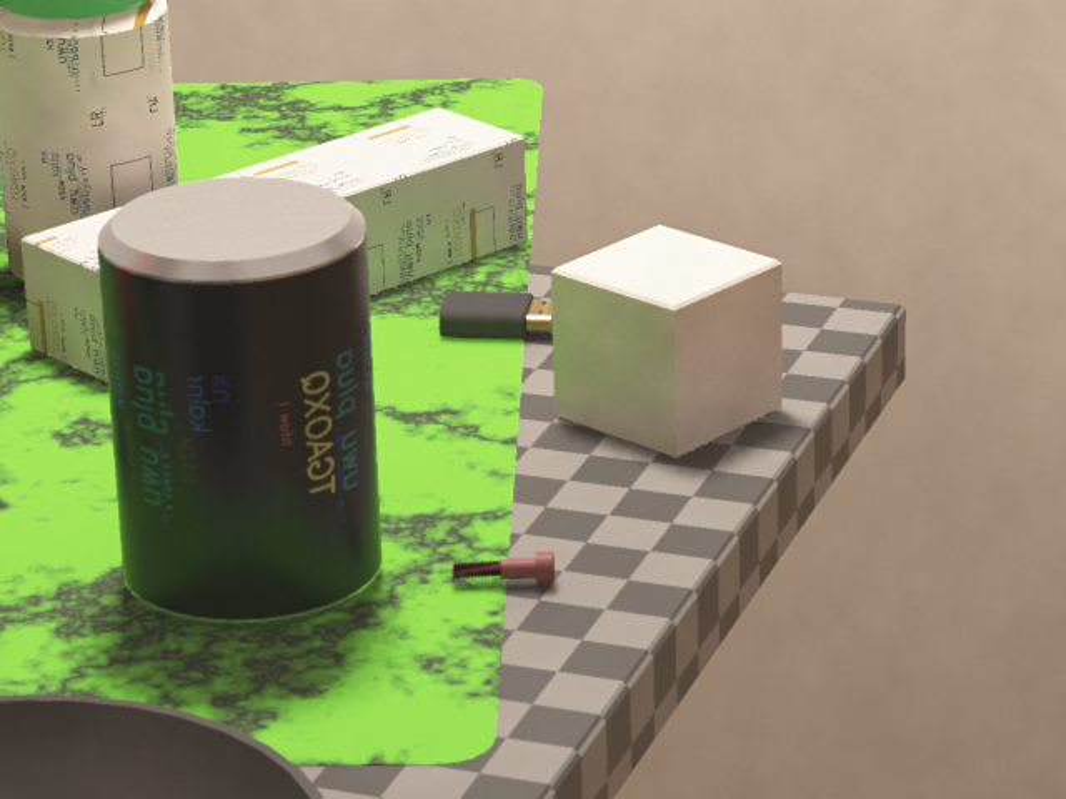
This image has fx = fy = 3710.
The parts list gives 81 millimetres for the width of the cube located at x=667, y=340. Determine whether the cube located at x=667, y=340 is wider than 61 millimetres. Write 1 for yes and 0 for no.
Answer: 1
